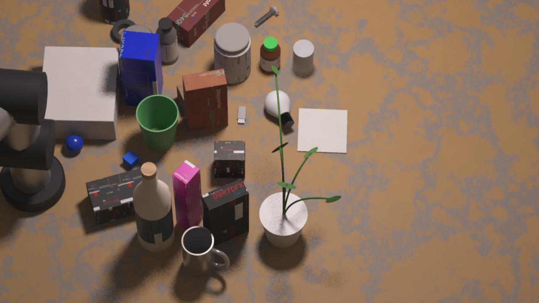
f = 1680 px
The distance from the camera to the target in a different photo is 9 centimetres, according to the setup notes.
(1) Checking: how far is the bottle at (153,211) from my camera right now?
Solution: 333 centimetres.
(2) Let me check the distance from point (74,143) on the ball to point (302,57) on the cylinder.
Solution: 52 centimetres.
